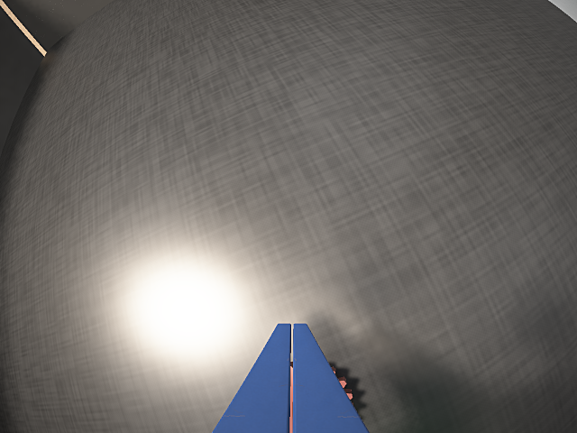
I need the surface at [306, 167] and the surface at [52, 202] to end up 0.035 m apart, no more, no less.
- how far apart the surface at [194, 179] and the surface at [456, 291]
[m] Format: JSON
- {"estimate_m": 0.206}
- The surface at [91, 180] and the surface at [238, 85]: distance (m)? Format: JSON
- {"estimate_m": 0.183}
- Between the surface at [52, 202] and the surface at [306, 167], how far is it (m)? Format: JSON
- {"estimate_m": 0.297}
